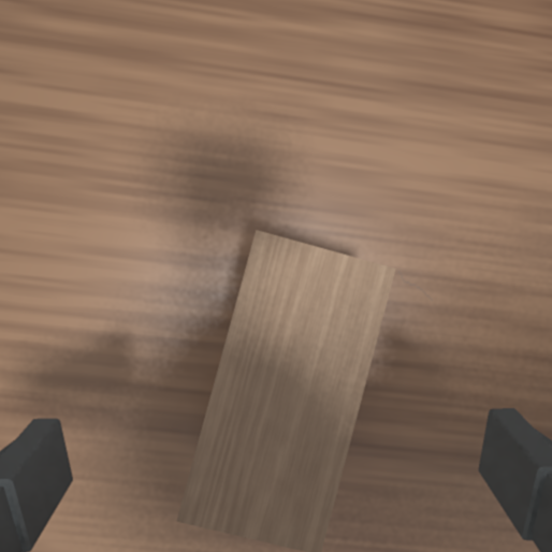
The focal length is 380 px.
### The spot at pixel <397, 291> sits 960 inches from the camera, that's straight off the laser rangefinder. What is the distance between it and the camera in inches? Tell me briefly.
About 6.3 inches, going by the photo. Is 960 inches a typo?

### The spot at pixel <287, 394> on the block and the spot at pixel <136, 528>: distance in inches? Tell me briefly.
Somewhere around 3.8 inches.

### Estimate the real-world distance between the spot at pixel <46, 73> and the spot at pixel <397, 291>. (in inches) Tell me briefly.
6.6 inches

